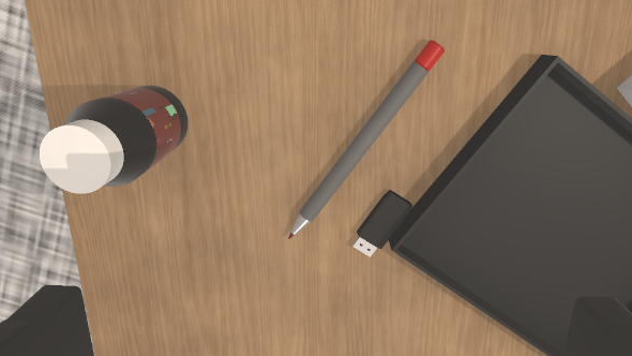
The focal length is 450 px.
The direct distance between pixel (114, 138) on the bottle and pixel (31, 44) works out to 121 mm.
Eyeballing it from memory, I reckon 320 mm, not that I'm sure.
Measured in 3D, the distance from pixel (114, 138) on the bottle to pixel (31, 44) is 121 mm.
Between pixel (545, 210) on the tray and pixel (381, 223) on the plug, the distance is 106 mm.
